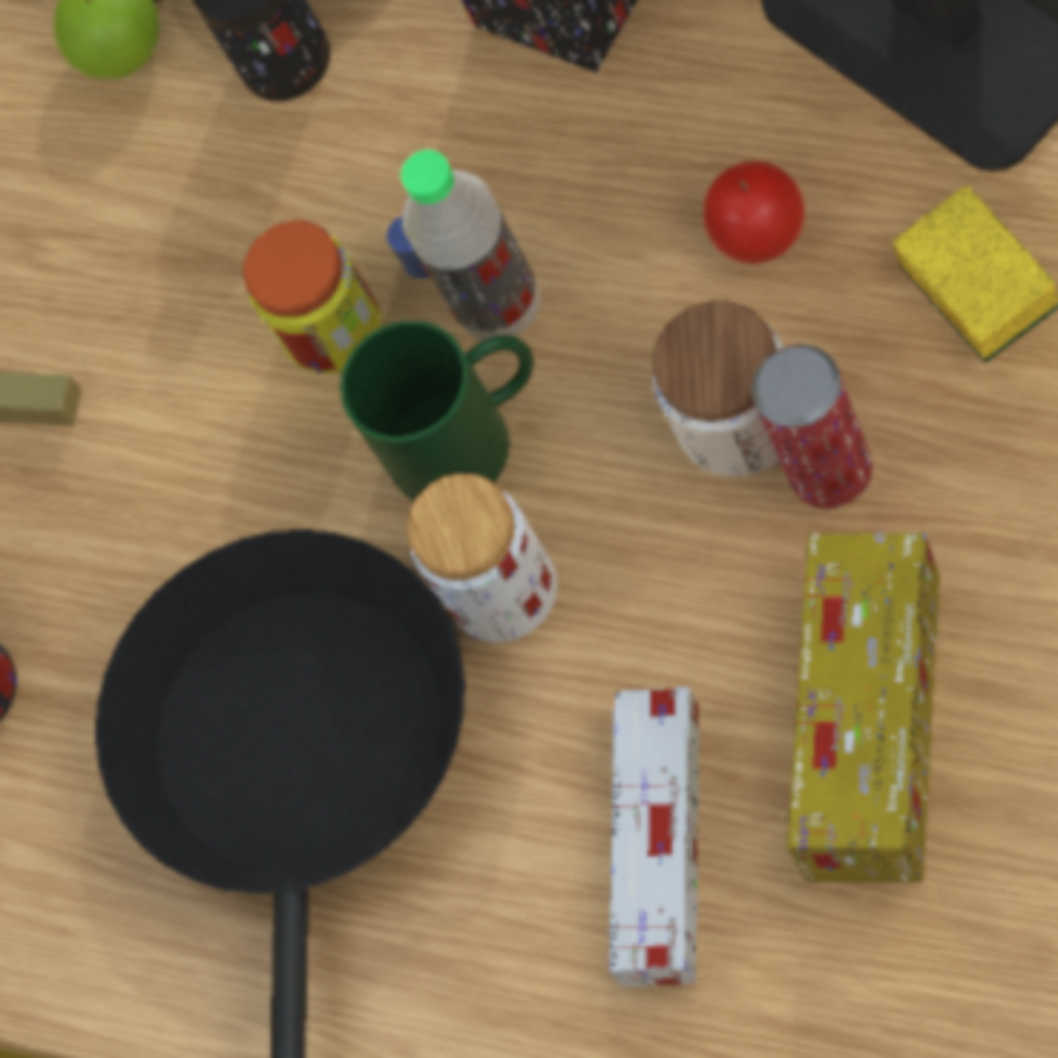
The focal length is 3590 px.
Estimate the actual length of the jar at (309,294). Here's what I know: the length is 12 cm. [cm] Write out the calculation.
Actual size ≈ 12.0 cm (given)
No estimate is needed, so the answer is 12.0 cm.
